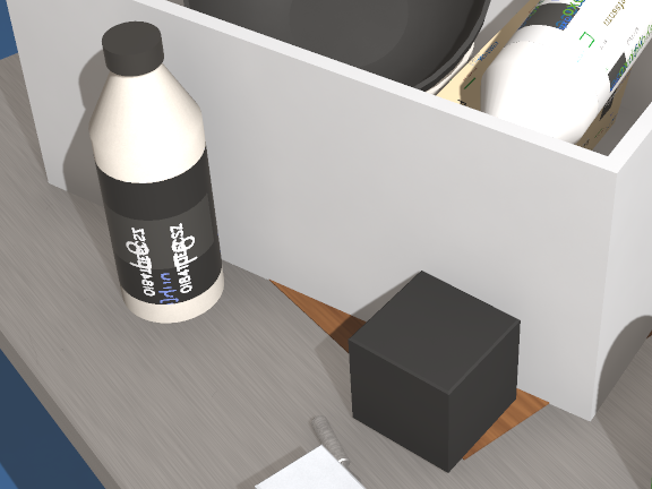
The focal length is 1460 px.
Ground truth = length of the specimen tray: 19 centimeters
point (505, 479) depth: 74 centimeters
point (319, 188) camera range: 78 centimeters
